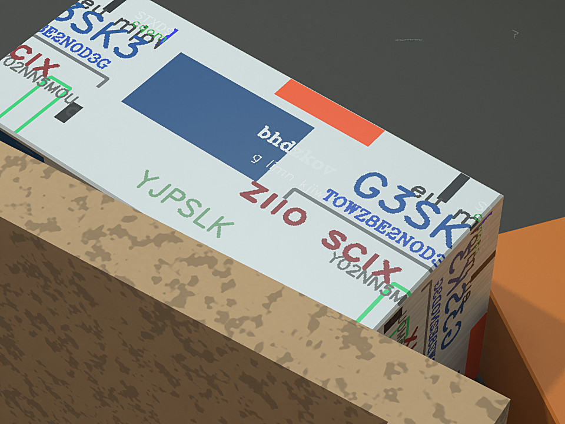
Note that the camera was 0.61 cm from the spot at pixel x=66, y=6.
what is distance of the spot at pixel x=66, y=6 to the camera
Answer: That 0.61 cm doesn't fit this picture. I'd estimate 0.613 metres.
